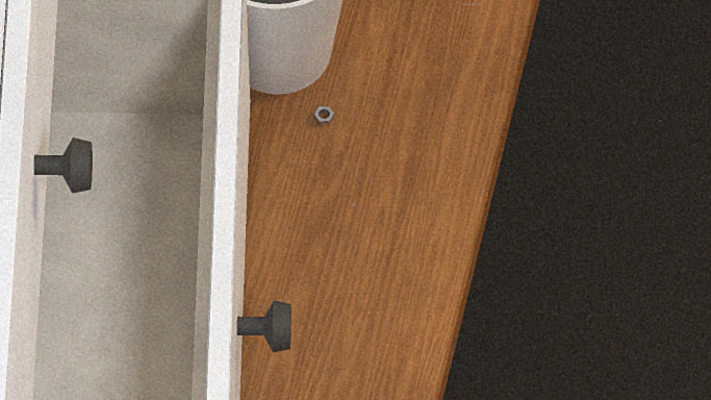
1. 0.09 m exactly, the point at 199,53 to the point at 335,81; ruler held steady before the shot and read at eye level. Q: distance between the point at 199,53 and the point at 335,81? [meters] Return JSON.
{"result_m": 0.09}
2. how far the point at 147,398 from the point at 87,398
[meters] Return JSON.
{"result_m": 0.03}
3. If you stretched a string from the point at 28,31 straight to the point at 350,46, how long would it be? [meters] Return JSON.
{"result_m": 0.33}
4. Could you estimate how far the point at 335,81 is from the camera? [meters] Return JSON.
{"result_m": 2.08}
